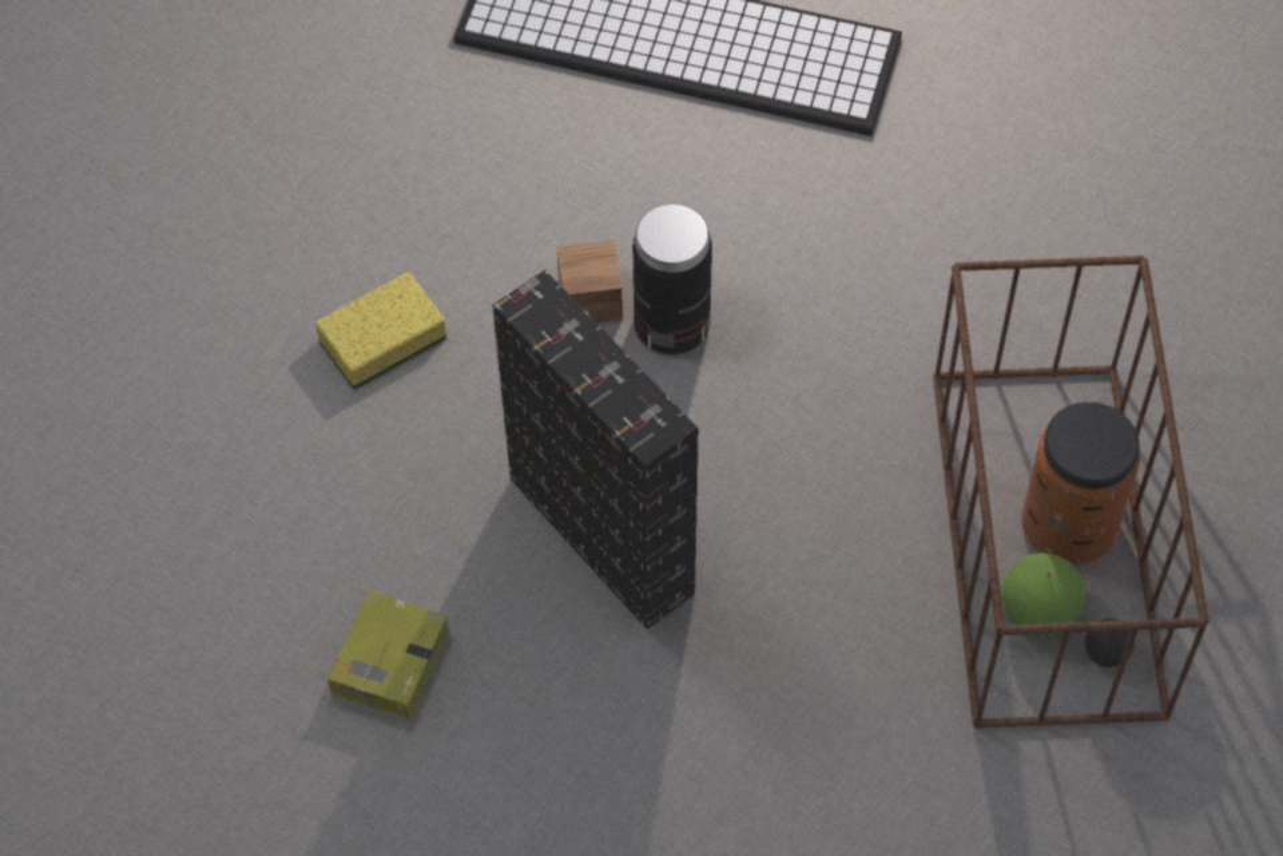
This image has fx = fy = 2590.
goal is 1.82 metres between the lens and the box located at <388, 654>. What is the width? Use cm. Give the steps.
Distance: about 224.9 cm
Edge pixels: (347, 636), (431, 672)
Size in the image = sqrt((431 - 347)^2 + (672 - 636)^2) = 91 px
Actual size = distance * size in the image / focal length = 224.9 * 91 / 2590 = 7.9 cm
